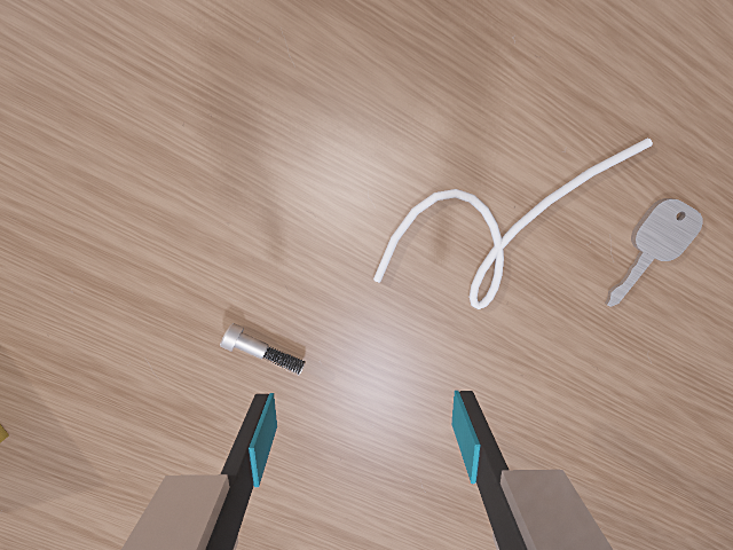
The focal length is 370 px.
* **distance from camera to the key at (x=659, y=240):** 0.163 m
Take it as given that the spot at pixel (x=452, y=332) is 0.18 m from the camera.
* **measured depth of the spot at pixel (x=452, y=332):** 0.18 m
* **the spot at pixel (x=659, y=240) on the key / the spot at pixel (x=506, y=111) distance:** 0.09 m
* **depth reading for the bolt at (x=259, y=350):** 0.172 m
